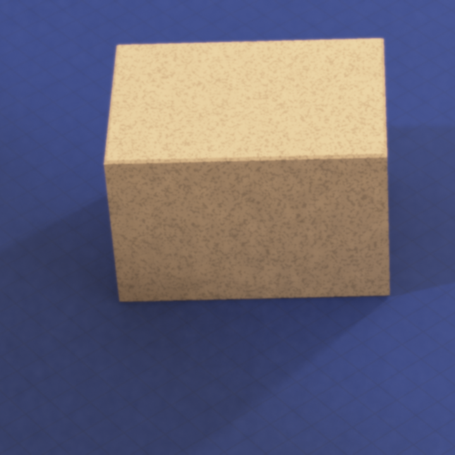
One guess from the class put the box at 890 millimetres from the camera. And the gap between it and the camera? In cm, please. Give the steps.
Actual size: about 8.4 cm
Edges: (105, 173), (387, 166)
Apparent size = sqrt((387 - 105)^2 + (173 - 166)^2) = 282 px
Focal length: about 2490 px
Depth = focal length * actual size / apparent size = 2490 * 8.4 / 282 = 74.2 cm
